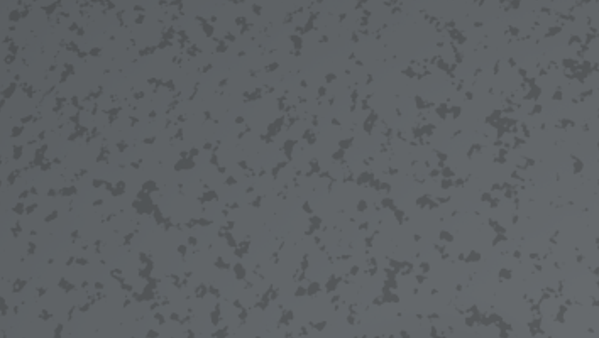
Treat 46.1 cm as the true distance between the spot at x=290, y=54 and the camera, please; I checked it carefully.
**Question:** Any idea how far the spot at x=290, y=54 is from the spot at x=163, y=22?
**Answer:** 6.7 cm

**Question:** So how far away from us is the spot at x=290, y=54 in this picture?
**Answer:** 46.1 cm

